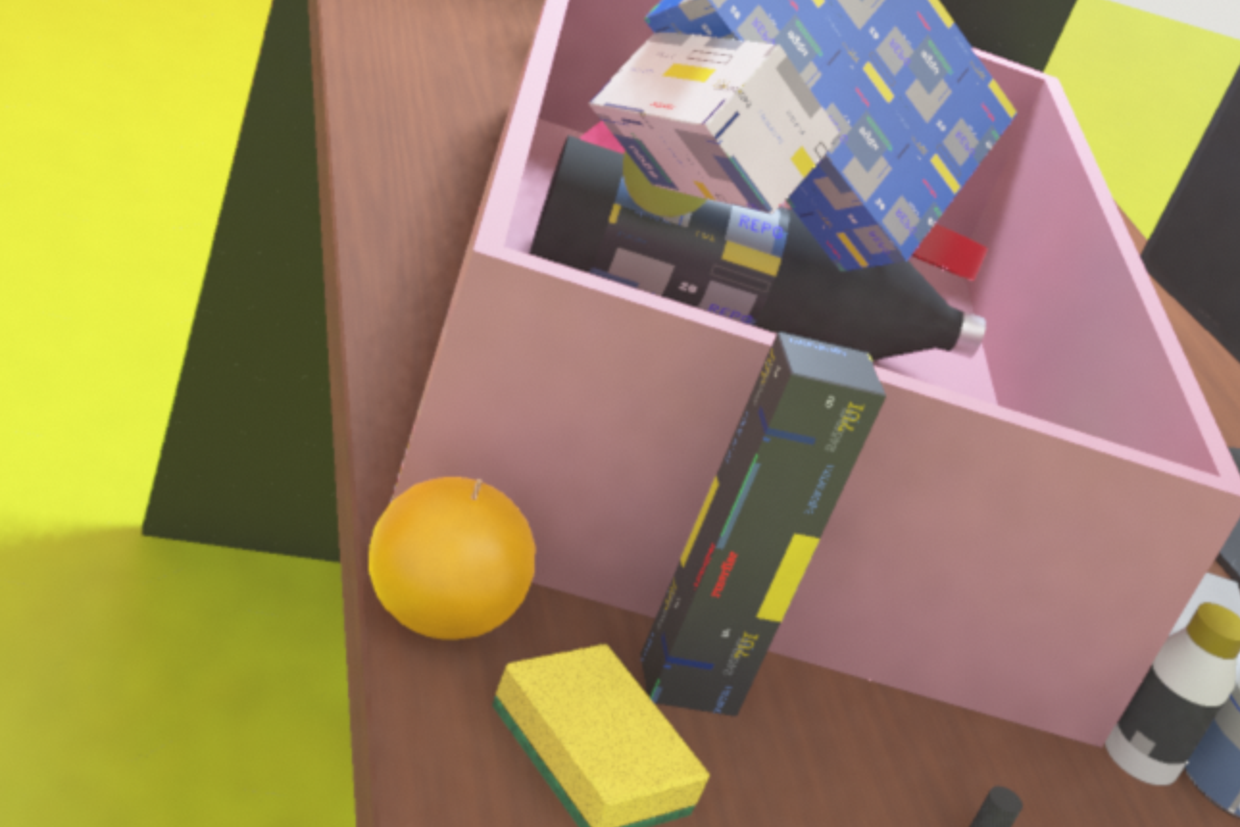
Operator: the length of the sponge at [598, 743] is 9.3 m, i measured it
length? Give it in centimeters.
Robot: It looks closer to 9.3 cm, so I'd double-check that 9.3 m.
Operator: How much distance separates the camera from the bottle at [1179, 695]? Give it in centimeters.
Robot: Approximately 92.6 cm.
